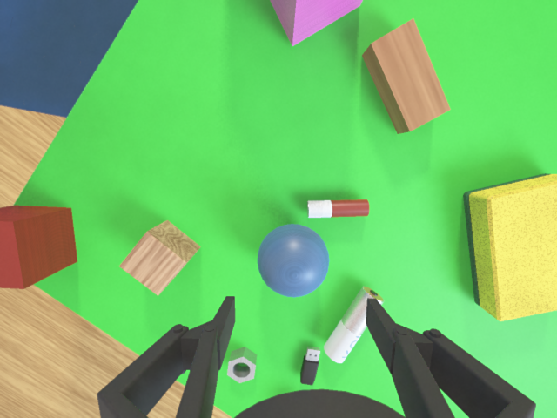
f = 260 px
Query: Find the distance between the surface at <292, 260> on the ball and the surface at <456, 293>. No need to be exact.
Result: 17 centimeters.
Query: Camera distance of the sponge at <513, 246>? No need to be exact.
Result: 20 centimeters.
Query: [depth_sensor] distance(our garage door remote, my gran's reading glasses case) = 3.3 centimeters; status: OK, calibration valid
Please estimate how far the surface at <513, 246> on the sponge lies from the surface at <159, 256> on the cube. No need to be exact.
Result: 27 centimeters.
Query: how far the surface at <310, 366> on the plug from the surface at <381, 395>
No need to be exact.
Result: 9 centimeters.
